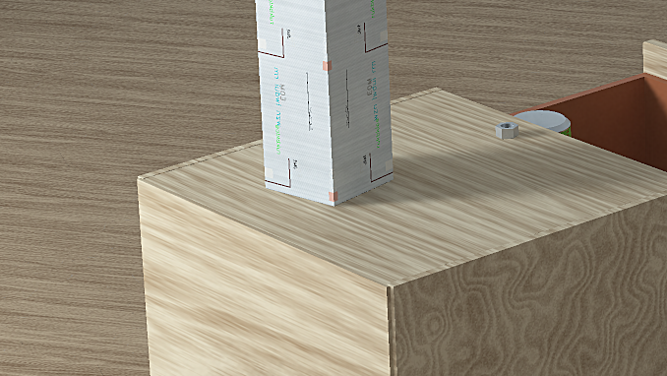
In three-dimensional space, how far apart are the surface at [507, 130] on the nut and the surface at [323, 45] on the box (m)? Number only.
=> 0.23
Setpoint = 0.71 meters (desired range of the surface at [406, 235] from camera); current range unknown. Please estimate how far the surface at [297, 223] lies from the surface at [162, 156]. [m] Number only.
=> 1.1
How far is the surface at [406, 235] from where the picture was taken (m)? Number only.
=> 2.75
